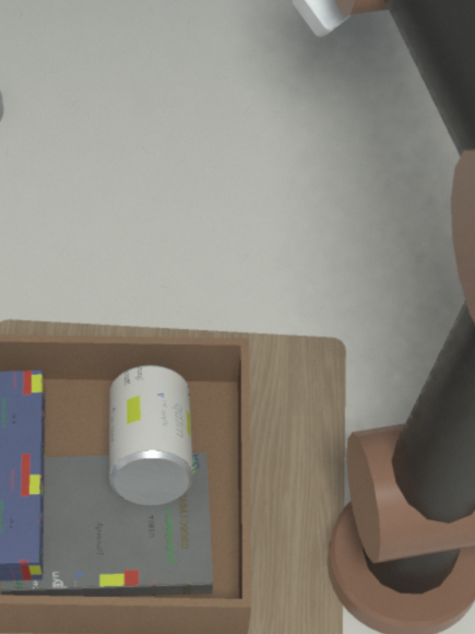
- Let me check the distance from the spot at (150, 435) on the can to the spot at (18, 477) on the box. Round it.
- 12 cm.
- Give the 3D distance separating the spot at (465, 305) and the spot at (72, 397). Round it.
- 61 cm.
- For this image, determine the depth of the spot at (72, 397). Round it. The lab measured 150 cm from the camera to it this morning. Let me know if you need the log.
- 150 cm.
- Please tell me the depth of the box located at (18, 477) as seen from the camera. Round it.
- 139 cm.
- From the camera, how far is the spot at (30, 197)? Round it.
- 162 cm.
